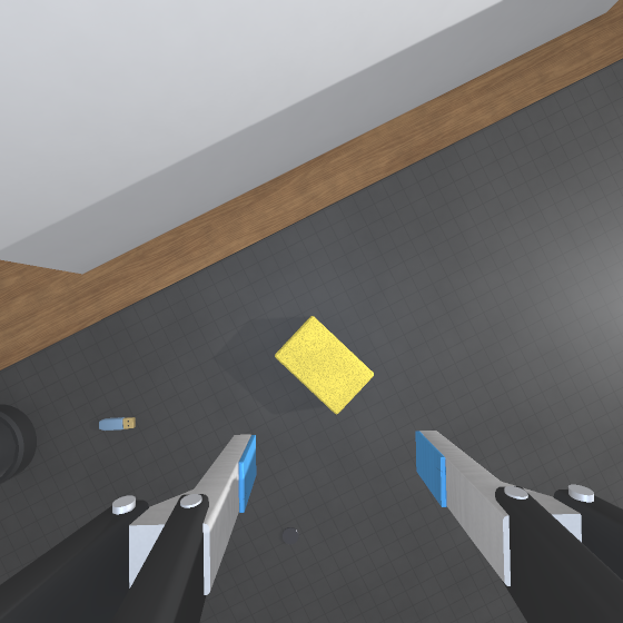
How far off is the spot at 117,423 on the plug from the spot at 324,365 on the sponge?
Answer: 25.4 cm
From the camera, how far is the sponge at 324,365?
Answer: 34.3 cm
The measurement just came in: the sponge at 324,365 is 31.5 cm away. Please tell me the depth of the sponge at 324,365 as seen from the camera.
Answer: 31.5 cm
